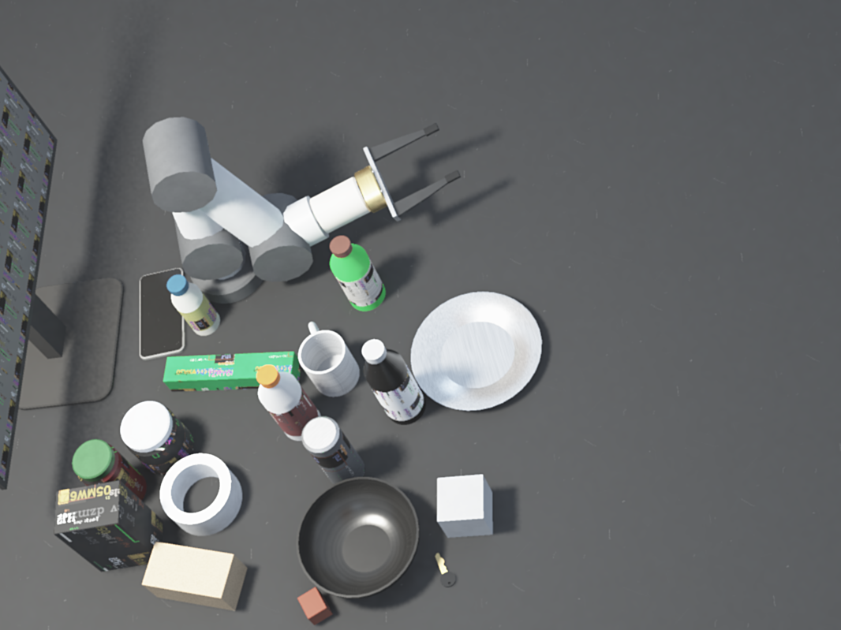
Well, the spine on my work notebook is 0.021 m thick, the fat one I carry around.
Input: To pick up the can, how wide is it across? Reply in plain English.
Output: The can: about 0.05 m.
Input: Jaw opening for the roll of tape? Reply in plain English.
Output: Around 0.12 m across.
